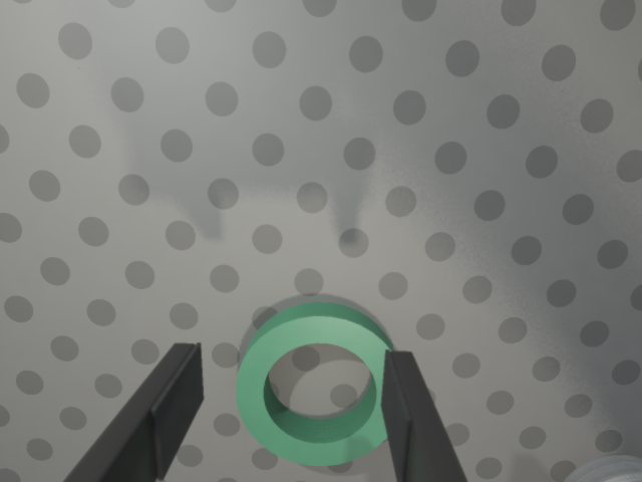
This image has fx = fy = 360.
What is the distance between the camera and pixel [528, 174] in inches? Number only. 9
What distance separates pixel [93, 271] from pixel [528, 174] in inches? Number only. 11.7
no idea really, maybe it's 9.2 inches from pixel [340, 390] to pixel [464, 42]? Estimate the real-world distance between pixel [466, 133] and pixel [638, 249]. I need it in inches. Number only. 5.6
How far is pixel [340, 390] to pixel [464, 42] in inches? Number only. 9.7
